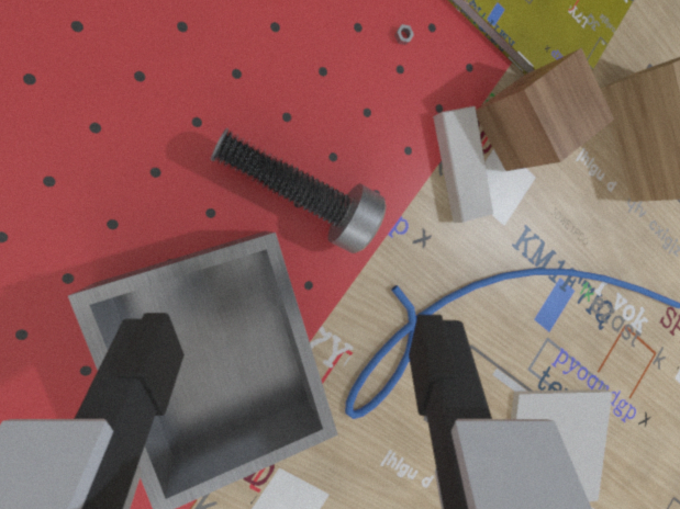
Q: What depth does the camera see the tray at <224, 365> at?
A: Approx. 0.238 m.
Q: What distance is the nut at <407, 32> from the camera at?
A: Approx. 0.256 m.
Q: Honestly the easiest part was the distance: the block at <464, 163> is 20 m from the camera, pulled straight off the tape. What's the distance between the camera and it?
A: I think there's been a mix-up: it looks like 0.263 m, not 20 m.
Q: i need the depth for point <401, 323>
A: Approx. 0.273 m.
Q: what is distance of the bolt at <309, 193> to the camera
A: Approx. 0.222 m.
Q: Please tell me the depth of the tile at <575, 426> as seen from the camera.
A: Approx. 0.317 m.
